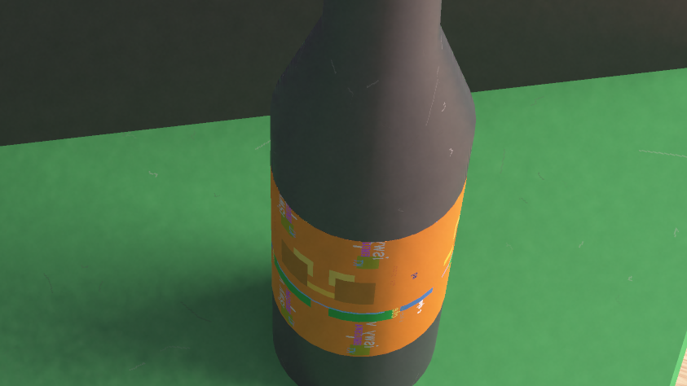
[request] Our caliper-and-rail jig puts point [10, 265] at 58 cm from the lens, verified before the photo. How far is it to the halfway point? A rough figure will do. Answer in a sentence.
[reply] That comes to 29 cm.
